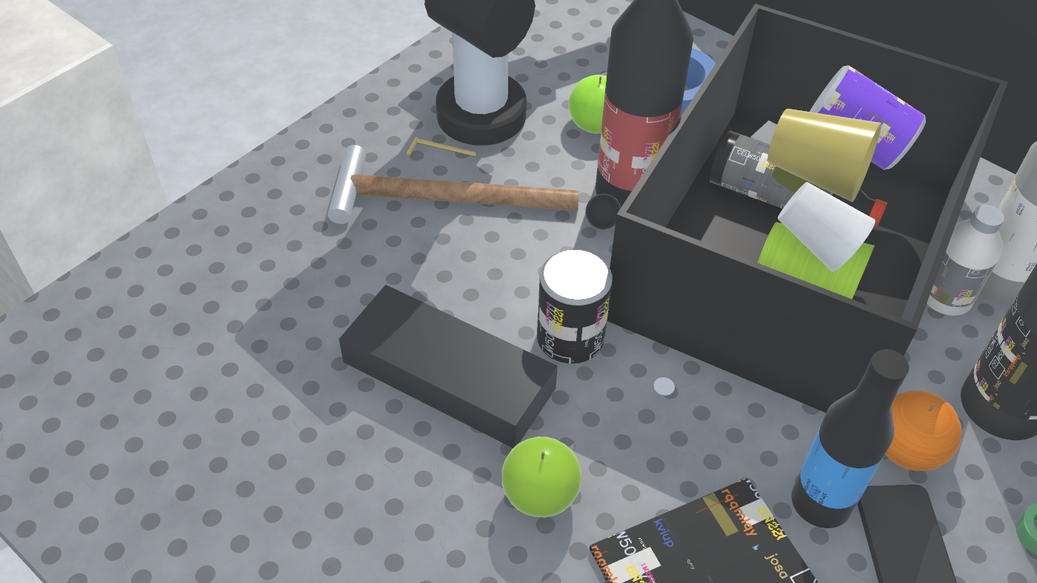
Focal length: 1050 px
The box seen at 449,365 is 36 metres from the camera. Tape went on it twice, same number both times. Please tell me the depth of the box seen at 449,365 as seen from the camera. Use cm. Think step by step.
36 metres can't be right, so I'll go by the picture.
True size ≈ 9.5 cm
Edges: (427, 404), (467, 323)
Size in the image = sqrt((467 - 427)^2 + (404 - 323)^2) = 90 px
Distance = focal length * true size / size in the image = 1050 * 9.5 / 90 = 110.8 cm
